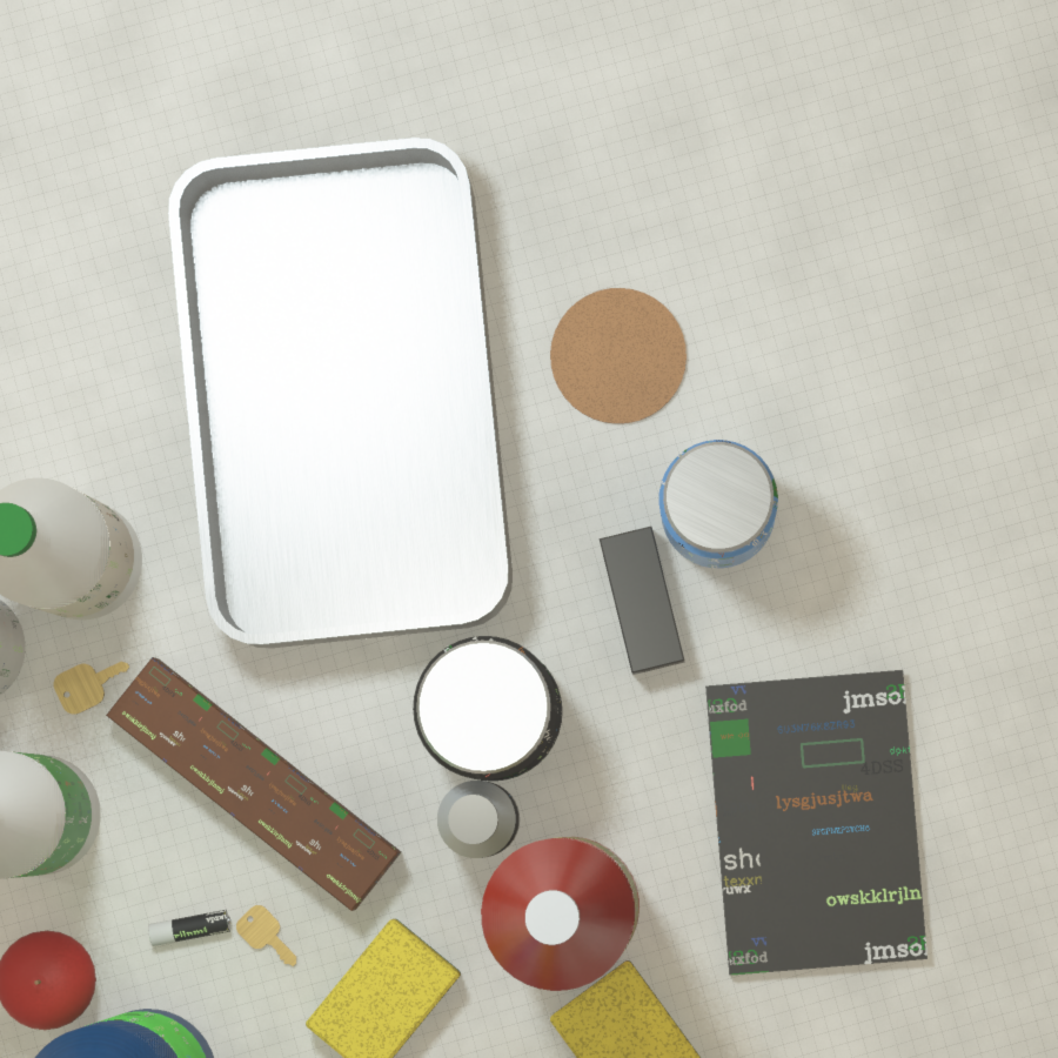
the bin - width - 0.19 m
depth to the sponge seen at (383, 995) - 2.71 m
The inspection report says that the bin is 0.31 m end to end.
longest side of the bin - 0.31 m
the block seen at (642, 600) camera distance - 2.75 m
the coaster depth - 2.79 m
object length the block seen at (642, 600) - 0.09 m
